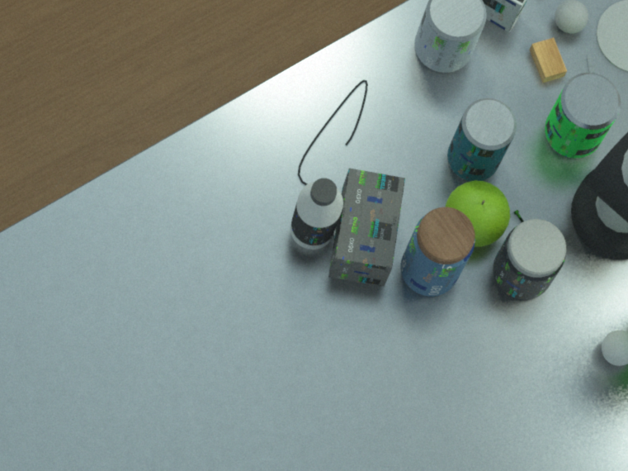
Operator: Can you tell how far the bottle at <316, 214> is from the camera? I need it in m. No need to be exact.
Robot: That's 2.7 m.
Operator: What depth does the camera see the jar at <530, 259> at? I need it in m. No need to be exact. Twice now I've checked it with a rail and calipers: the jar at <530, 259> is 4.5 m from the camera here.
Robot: The camera is 4.5 m from the jar at <530, 259>.
